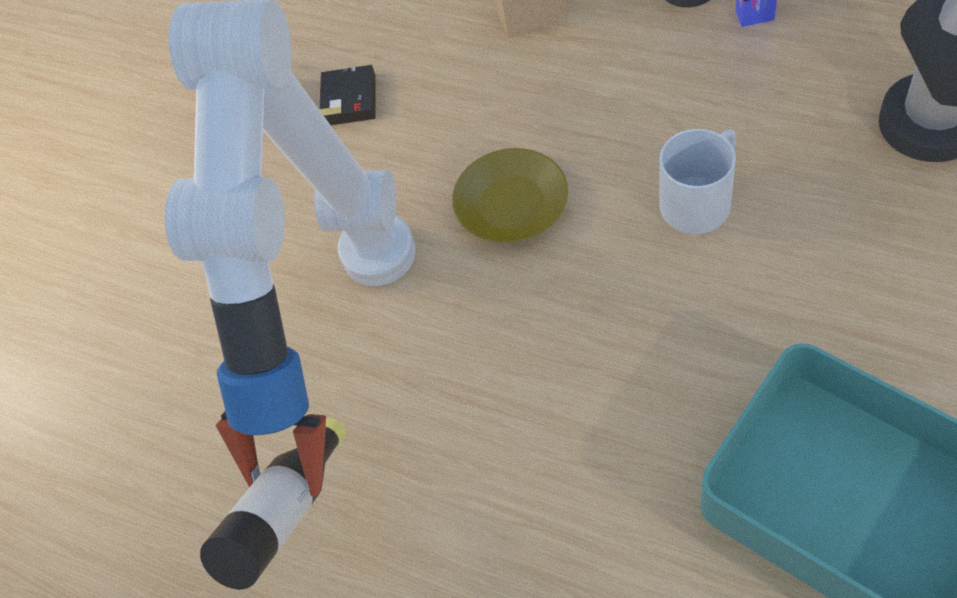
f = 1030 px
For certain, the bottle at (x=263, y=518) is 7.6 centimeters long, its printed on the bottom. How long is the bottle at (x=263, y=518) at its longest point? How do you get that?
True size = 7.6 cm (from the question)
No estimate is needed, so the answer is 7.6 cm.
